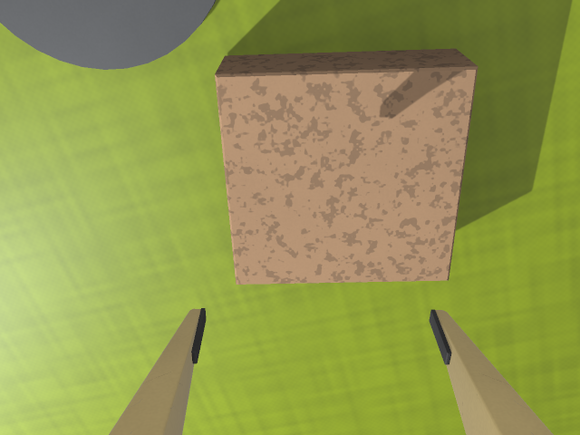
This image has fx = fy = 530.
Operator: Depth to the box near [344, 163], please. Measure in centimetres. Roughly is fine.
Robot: ~18 cm.
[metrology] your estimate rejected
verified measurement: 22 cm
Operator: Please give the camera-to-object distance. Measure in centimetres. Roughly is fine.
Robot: 22 cm.
